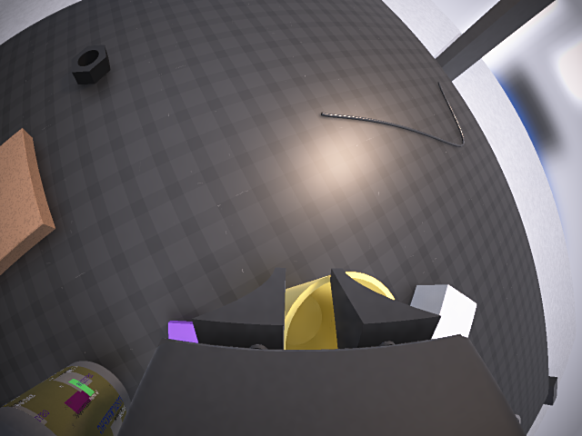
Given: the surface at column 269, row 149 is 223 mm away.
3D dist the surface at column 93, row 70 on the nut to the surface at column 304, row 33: 251 mm
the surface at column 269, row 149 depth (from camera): 223 mm
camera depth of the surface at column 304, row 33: 276 mm
